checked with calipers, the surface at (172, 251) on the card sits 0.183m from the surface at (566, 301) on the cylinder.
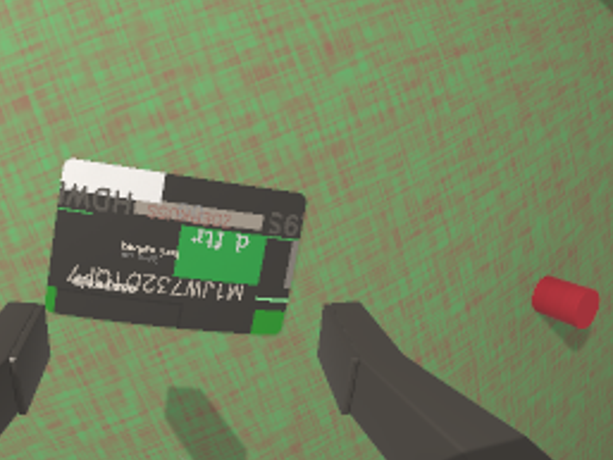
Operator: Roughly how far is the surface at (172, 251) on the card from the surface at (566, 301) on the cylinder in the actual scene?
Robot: 0.183m
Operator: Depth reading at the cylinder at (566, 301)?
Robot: about 0.236m
